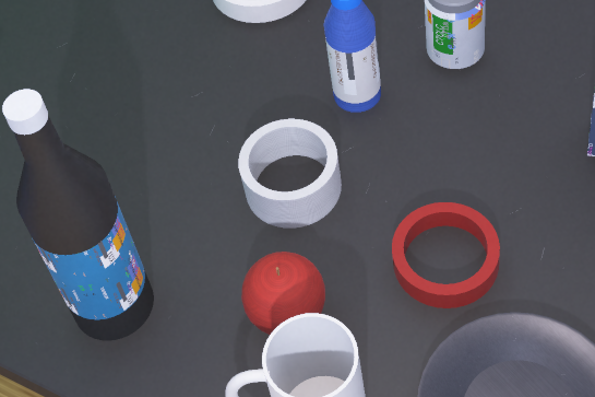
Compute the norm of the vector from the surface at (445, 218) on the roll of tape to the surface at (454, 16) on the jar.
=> 20cm
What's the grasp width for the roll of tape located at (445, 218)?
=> 10cm
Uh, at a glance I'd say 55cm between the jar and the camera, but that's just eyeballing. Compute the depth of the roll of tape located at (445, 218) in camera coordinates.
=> 113cm
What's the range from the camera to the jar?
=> 120cm
